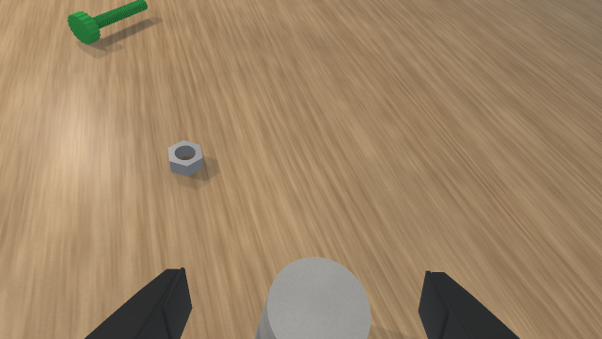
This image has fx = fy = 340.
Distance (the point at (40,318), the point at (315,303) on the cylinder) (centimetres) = 10.1
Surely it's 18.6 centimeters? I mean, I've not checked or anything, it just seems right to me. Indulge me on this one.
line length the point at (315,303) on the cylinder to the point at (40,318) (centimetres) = 10.1
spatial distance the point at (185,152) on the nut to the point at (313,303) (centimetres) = 11.4
